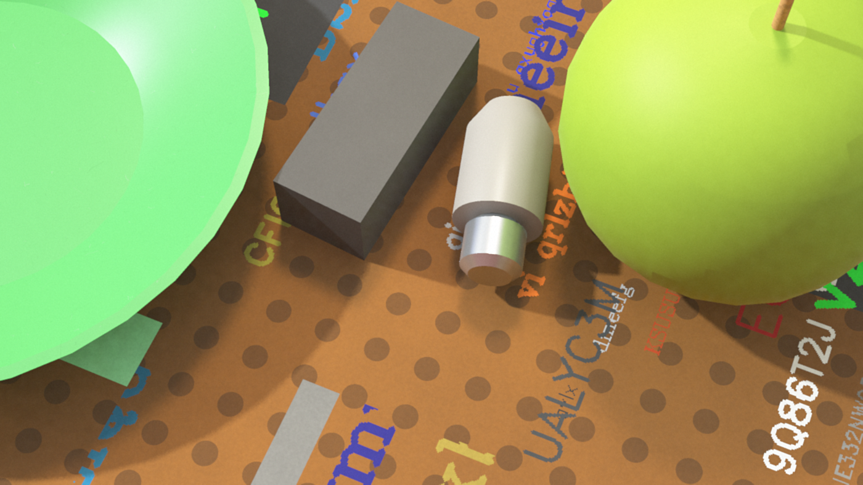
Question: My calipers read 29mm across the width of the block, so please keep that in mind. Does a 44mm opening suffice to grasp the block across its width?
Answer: Yes

